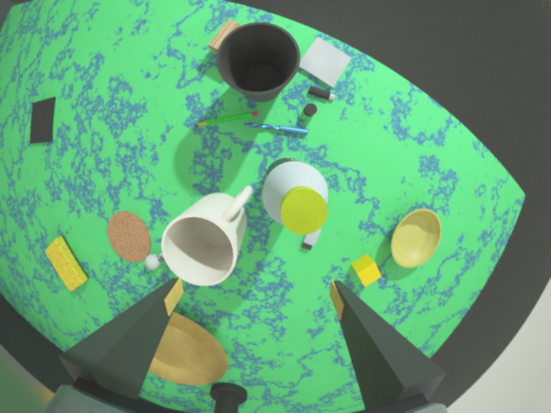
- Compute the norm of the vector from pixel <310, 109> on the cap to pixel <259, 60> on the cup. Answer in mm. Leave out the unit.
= 94
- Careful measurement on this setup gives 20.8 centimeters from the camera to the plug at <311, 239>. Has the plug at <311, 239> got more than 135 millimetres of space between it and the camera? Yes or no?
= Yes
